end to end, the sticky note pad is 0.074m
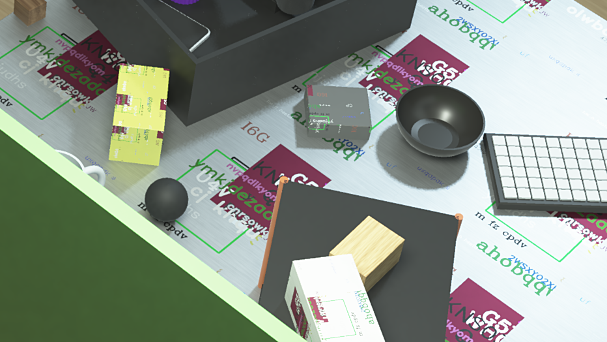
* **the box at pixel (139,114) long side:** 0.13m
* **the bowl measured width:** 0.12m
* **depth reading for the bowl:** 2.87m
